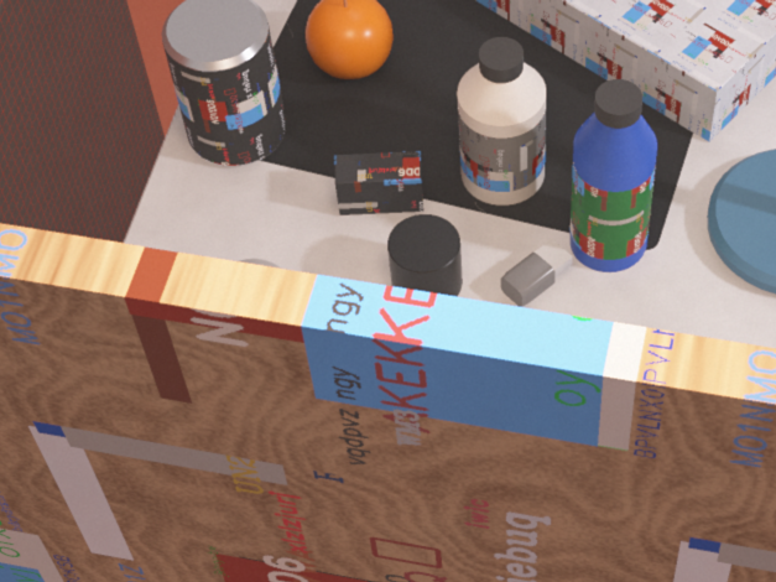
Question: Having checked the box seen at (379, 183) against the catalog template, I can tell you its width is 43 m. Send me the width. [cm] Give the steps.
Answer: 43 m can't be right, so I'll go by the picture.
Distance from the camera ≈ 117.8 cm
Edge pixels: (377, 154), (380, 213)
Apparent size = √((380 - 377)² + (213 - 154)²) = 59 px
Focal length ≈ 1660 px
Physical size = distance from the camera × apparent size / focal length = 117.8 × 59 / 1660 = 4.2 cm
